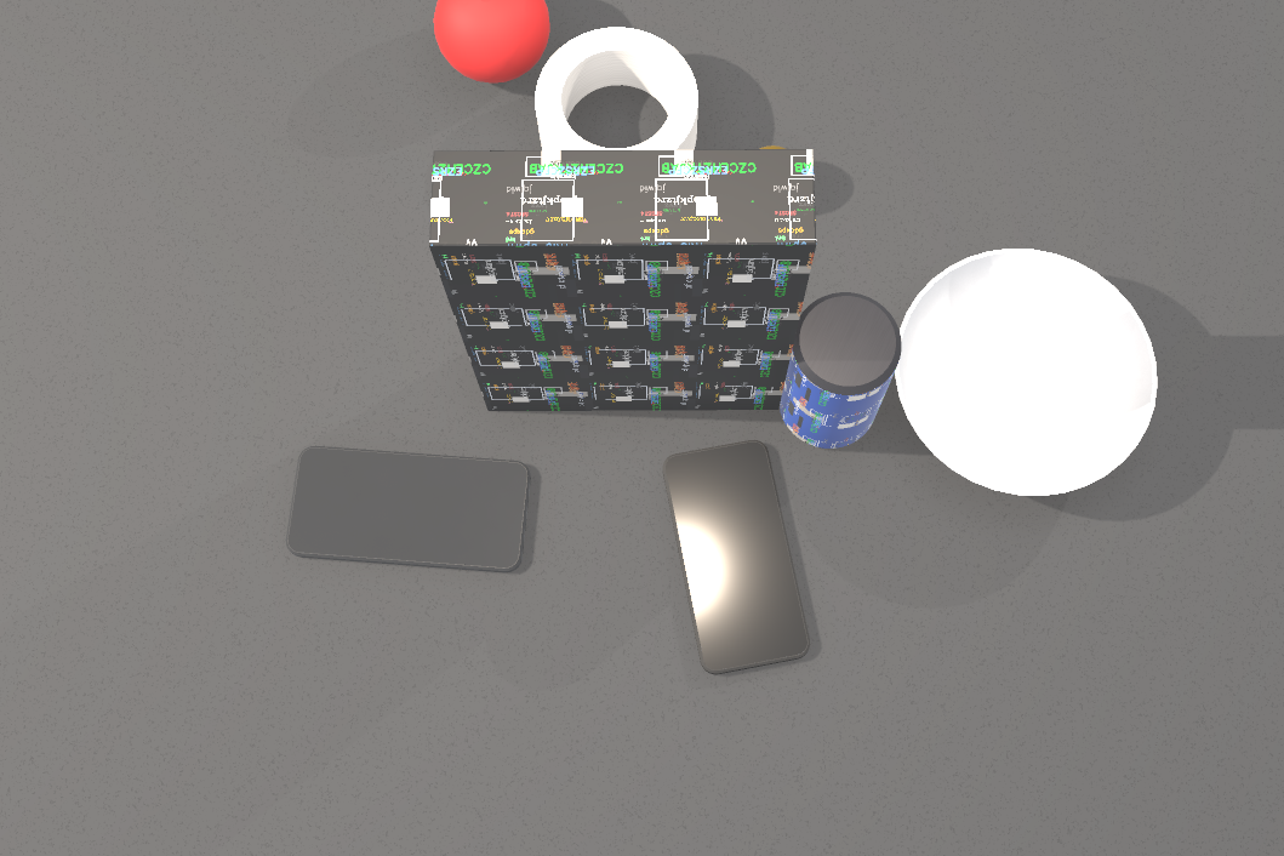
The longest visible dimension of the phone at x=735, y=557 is 0.15 m.
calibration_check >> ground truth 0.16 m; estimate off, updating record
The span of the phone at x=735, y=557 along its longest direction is 0.16 m.
